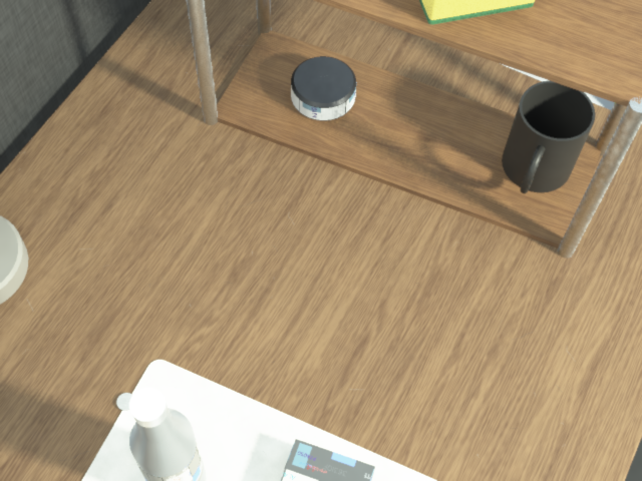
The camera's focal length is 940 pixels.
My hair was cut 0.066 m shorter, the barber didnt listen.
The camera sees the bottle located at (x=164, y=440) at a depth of 0.84 m.
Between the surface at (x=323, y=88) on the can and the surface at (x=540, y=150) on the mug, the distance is 0.291 m.
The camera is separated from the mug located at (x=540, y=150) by 1.093 m.
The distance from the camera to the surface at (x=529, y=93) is 1.126 m.
